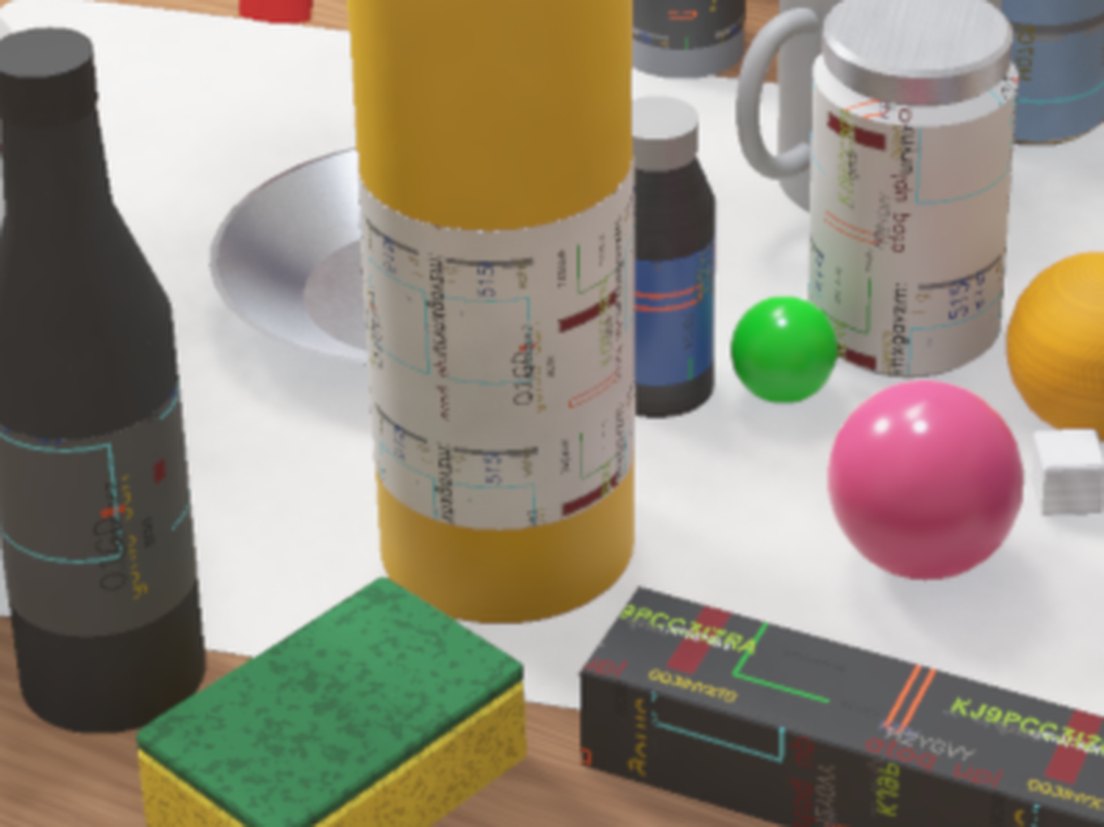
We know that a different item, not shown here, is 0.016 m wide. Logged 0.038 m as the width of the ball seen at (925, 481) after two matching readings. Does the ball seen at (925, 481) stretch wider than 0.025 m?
yes

